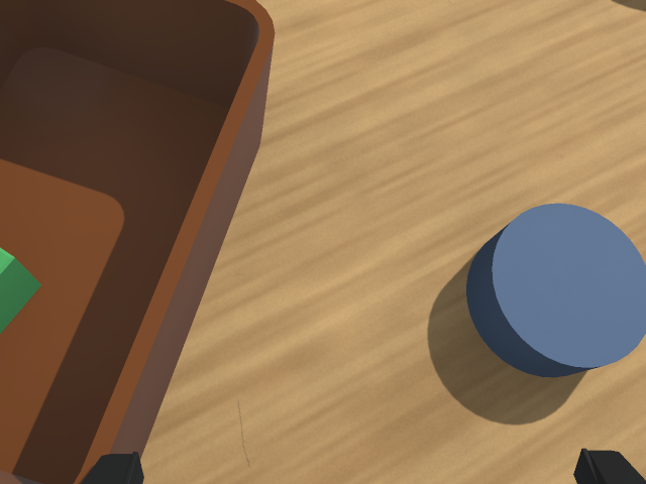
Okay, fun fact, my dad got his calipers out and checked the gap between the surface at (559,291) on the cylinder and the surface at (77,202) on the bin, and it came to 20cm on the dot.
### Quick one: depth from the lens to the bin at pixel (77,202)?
around 26cm

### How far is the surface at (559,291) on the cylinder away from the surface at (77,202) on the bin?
20cm

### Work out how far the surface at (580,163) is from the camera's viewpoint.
around 31cm

